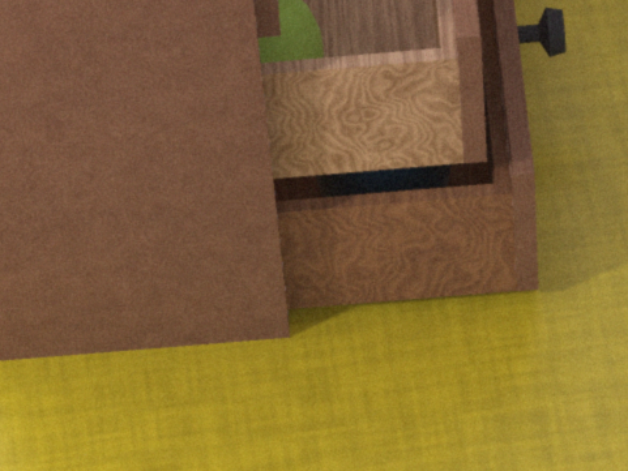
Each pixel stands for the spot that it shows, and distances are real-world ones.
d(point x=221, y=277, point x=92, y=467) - 12 cm
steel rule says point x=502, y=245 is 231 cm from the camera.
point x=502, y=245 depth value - 231 cm
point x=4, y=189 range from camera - 223 cm
